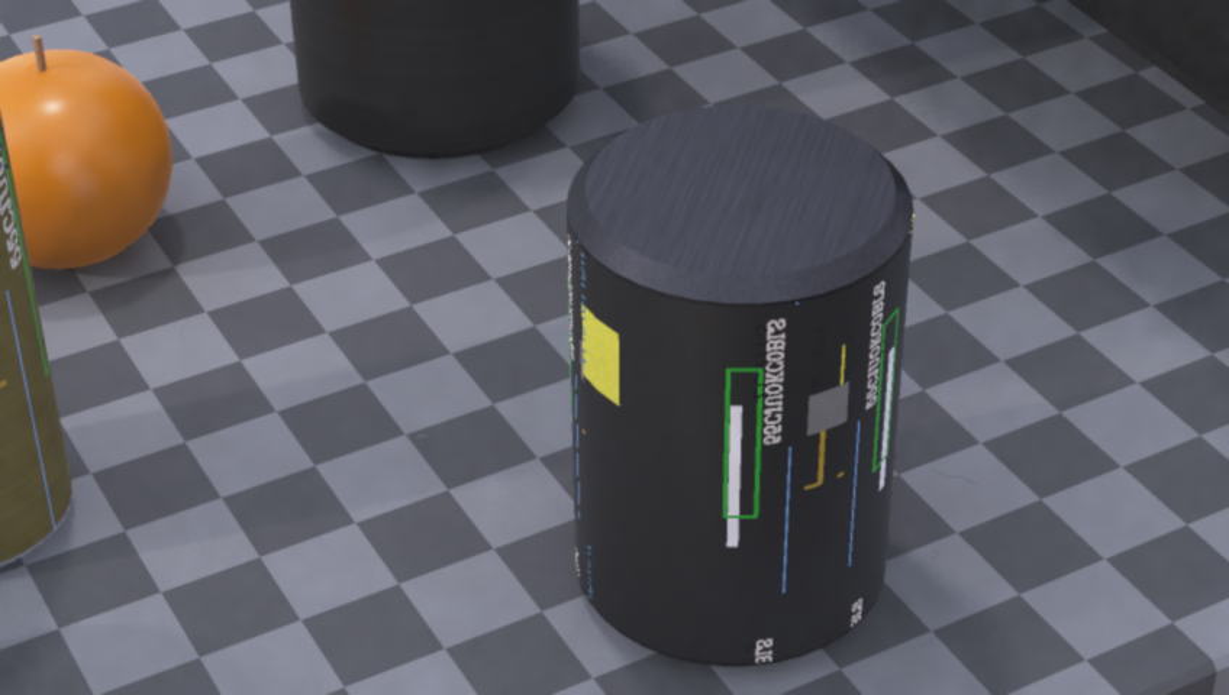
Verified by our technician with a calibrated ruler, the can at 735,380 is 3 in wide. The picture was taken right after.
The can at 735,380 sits 21 in from the camera.
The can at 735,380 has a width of 3 in.
